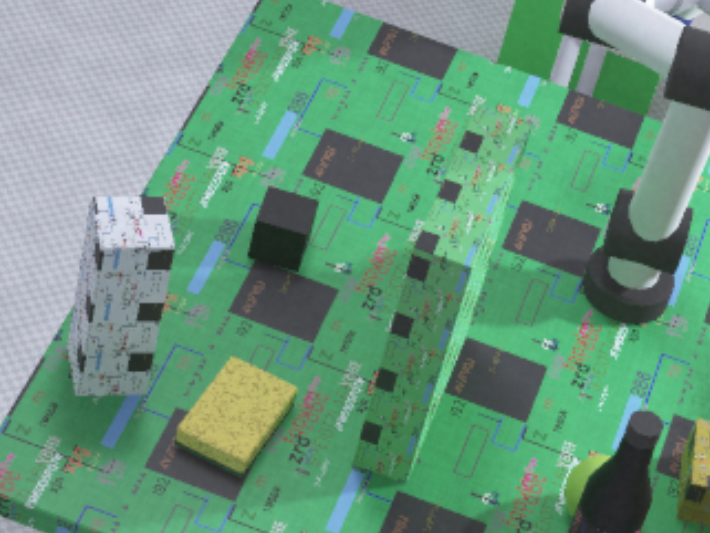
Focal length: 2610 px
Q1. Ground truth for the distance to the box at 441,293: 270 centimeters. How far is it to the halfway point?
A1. 135 centimeters

